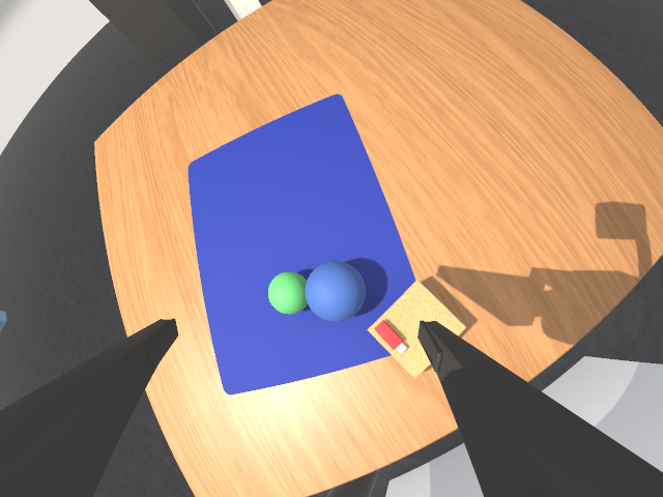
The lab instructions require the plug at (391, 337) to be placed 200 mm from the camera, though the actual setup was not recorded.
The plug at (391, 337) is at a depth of 276 mm.
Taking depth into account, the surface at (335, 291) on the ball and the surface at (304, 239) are 99 mm apart.
